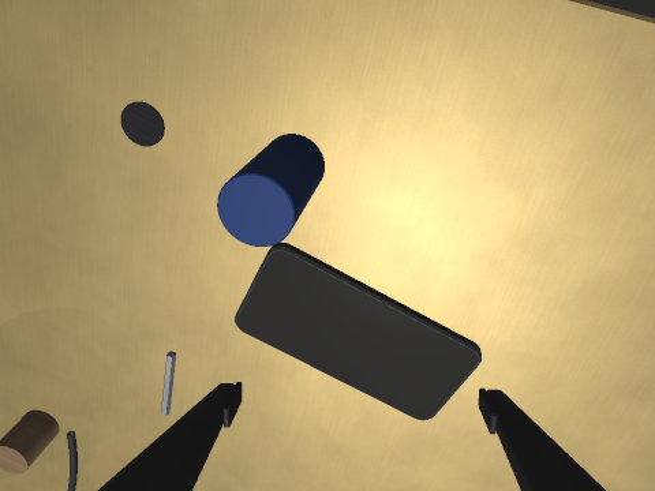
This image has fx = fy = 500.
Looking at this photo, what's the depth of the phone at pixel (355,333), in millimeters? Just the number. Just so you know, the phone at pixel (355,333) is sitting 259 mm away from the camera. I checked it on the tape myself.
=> 259
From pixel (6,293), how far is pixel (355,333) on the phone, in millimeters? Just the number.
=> 202
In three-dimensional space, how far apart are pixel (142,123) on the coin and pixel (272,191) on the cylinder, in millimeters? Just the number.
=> 95
